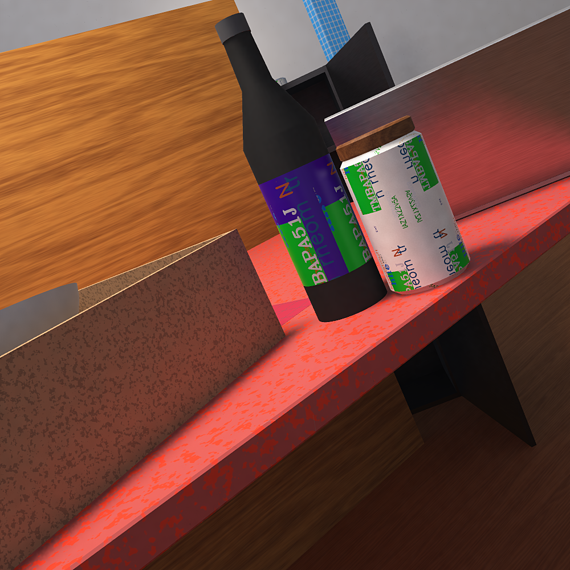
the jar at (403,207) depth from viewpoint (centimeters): 56.9
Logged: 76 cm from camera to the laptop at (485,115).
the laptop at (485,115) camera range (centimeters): 76
